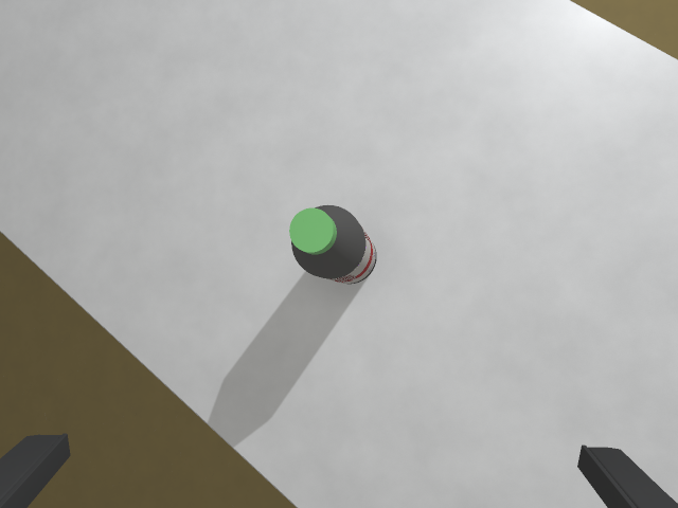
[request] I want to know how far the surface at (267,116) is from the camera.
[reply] 505 mm
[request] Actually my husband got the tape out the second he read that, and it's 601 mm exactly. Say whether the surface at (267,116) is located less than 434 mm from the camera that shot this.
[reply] nope
